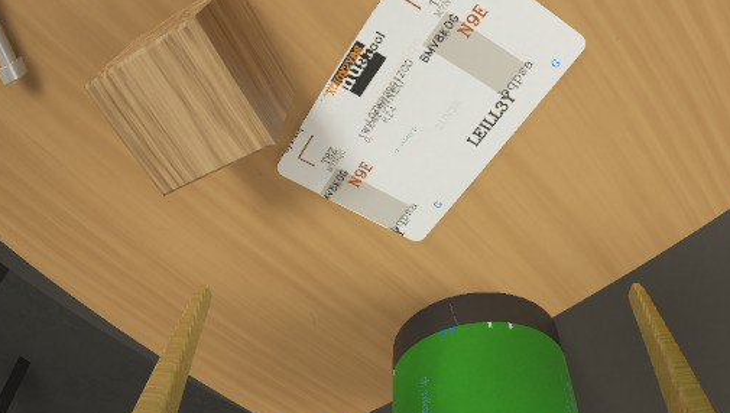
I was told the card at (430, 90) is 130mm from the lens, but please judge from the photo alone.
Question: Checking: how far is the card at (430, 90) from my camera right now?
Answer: around 155mm

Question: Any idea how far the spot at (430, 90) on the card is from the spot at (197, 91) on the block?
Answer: around 66mm

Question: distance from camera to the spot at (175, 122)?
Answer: around 126mm

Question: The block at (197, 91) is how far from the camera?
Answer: around 121mm

